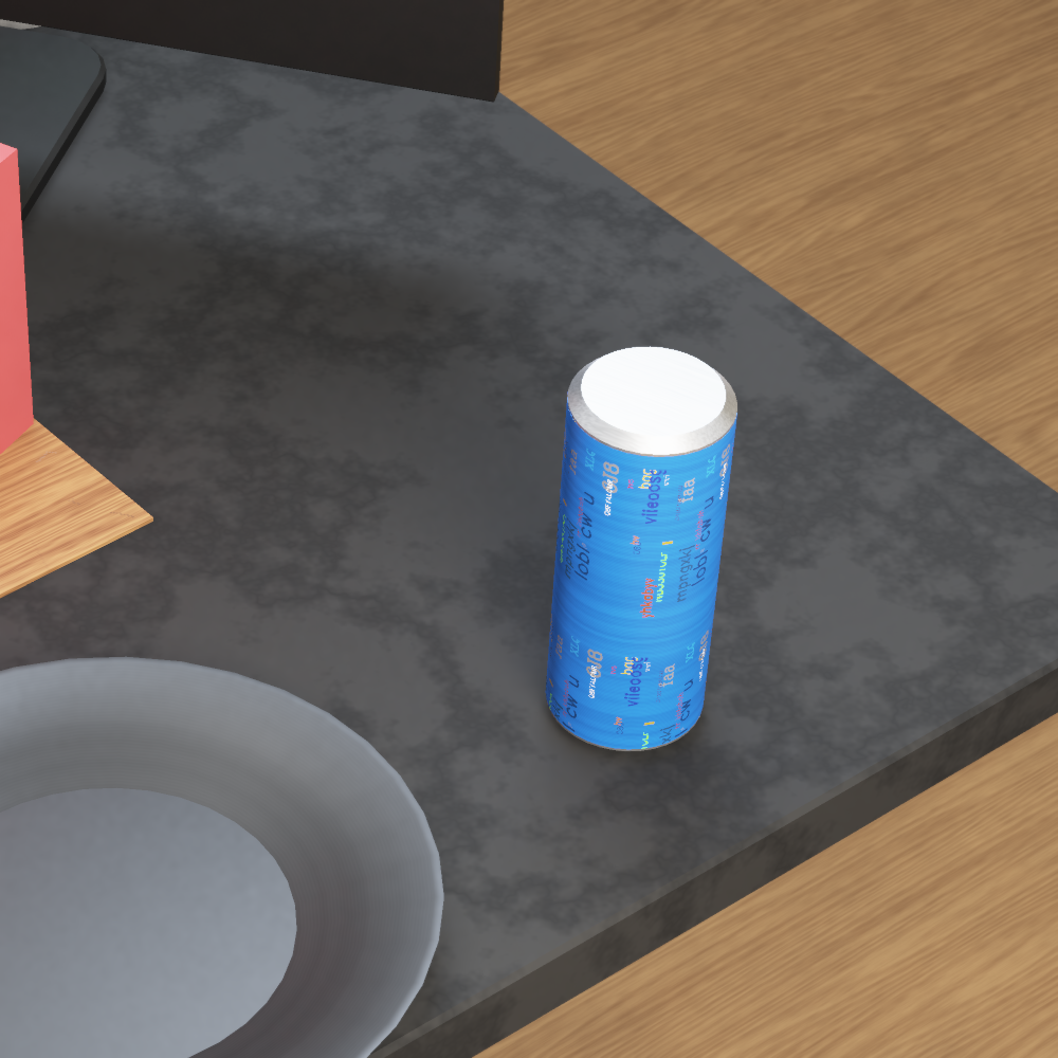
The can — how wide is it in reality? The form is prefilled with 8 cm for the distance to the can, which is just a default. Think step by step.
Distance from the camera ≈ 104.3 cm
Edges: (557, 543), (720, 555)
Apparent size = √((720 - 557)² + (555 - 543)²) = 163 px
Focal length ≈ 3280 px
Physical size = distance from the camera · apparent size / focal length = 104.3 · 163 / 3280 = 5.2 cm
